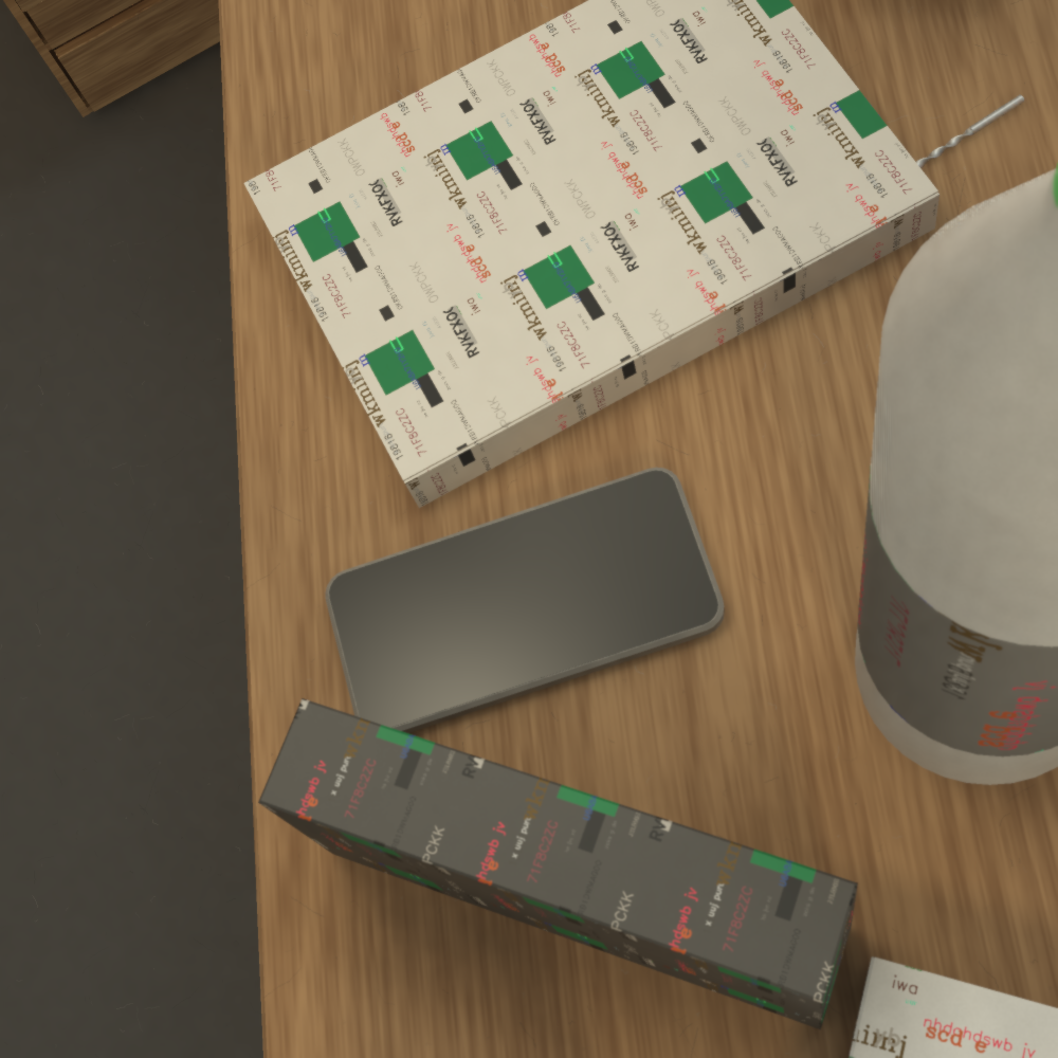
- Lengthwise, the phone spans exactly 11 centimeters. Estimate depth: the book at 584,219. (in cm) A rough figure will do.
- It's 49 centimeters away.
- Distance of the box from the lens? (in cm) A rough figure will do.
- 37 centimeters.
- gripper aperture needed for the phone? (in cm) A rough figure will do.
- 5 centimeters wide.
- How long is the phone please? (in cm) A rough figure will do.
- Using the given value, 11 centimeters.
